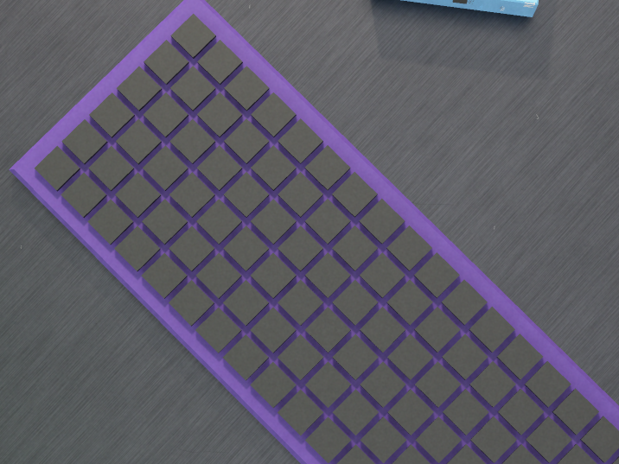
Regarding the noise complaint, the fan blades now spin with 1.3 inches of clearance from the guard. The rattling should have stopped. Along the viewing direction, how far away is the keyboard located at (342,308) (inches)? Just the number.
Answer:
34.5
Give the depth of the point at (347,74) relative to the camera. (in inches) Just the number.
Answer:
35.8
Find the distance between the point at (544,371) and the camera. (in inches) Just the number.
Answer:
34.3
